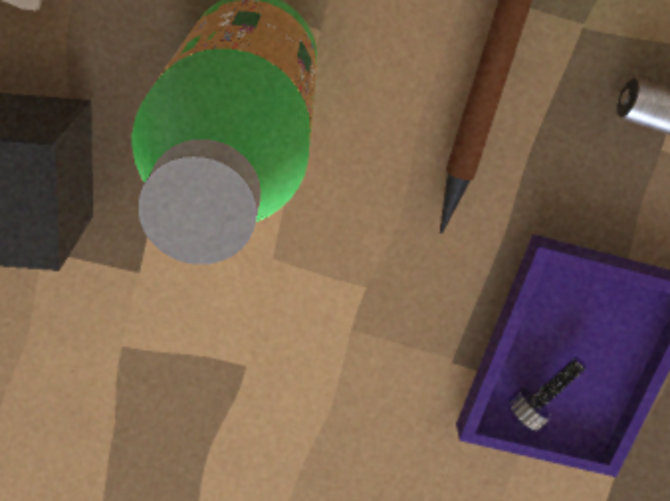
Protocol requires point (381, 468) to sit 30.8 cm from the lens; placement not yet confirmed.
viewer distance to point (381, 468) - 46.1 cm.
